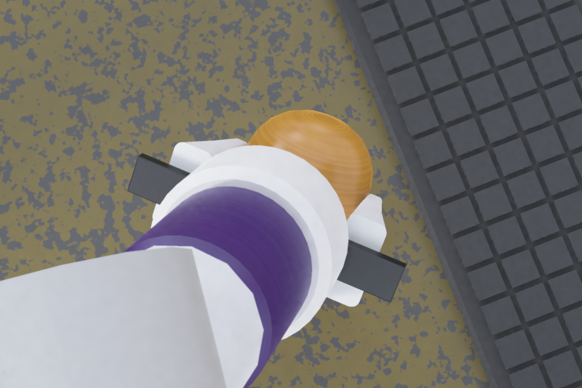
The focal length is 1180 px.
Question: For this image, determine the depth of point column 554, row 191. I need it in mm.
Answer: The depth is 624 mm.

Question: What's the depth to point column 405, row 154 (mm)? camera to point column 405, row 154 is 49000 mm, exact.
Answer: Roughly 631 mm. The 49000 mm figure must have the wrong number or unit.

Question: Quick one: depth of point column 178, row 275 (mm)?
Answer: About 304 mm from the camera.

